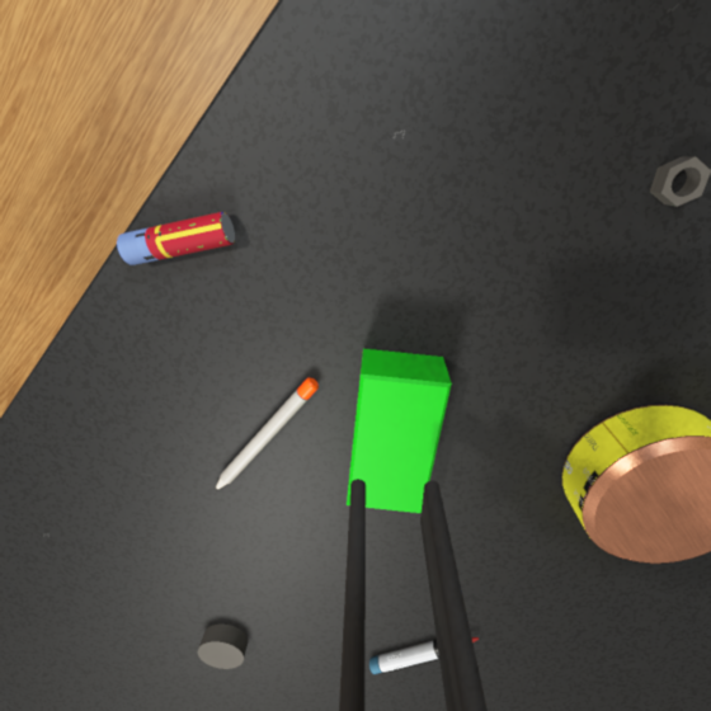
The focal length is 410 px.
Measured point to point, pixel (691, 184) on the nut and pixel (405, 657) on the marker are 352 mm apart.
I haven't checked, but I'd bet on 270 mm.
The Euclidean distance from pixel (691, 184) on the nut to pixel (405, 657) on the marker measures 352 mm.
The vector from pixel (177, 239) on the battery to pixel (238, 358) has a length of 68 mm.
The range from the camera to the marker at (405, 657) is 317 mm.
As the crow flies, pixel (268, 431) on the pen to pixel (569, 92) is 209 mm.
